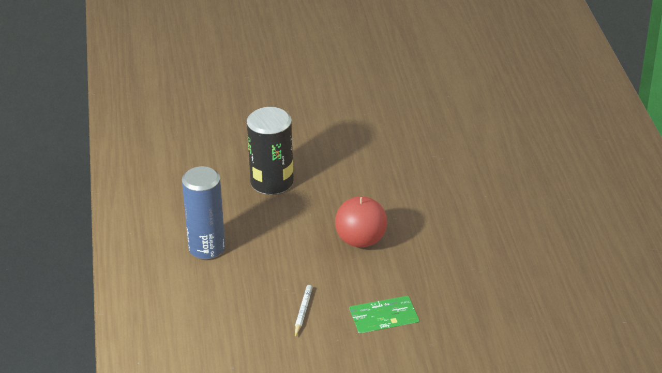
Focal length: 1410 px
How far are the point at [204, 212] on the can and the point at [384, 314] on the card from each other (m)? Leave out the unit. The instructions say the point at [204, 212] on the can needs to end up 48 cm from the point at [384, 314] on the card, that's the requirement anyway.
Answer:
0.29
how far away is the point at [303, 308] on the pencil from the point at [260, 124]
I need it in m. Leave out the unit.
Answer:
0.3
